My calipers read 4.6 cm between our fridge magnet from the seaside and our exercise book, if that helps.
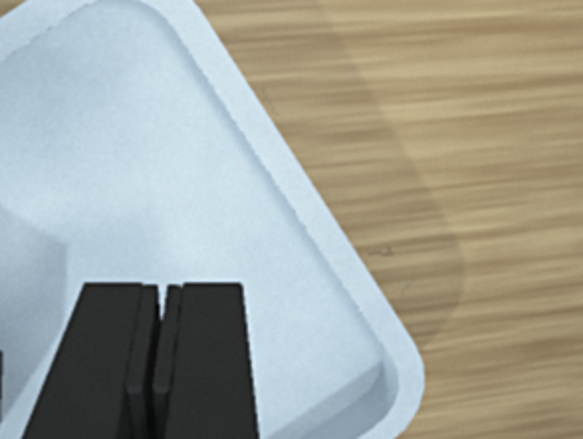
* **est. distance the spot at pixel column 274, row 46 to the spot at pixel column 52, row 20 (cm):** 4.7
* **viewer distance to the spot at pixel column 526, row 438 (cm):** 18.6
